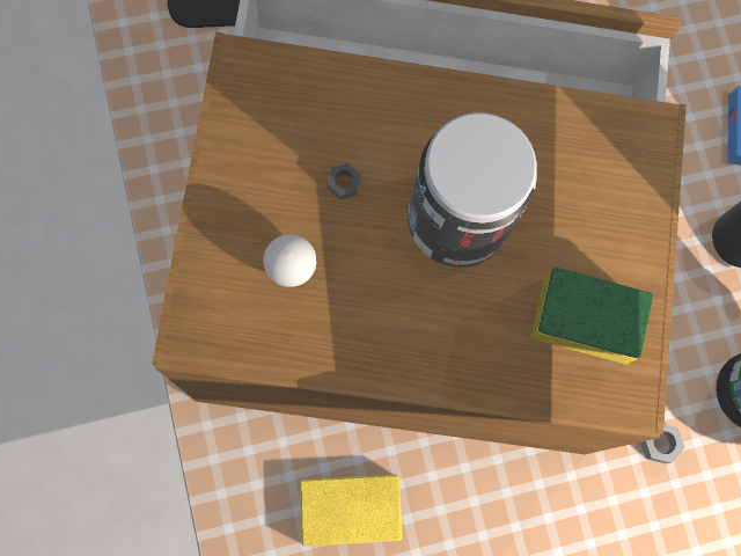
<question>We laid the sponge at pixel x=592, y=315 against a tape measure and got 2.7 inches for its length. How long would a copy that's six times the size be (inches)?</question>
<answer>16.2 inches.</answer>
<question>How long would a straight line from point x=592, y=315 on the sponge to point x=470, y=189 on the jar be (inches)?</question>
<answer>~5.1 inches.</answer>
